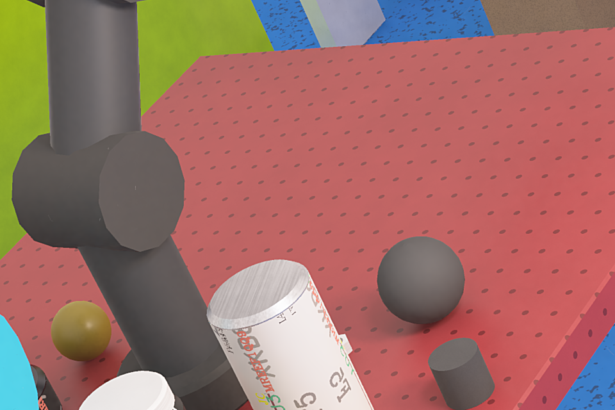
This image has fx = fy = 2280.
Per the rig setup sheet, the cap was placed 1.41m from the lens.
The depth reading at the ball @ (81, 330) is 1.64m.
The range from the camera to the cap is 1.41m.
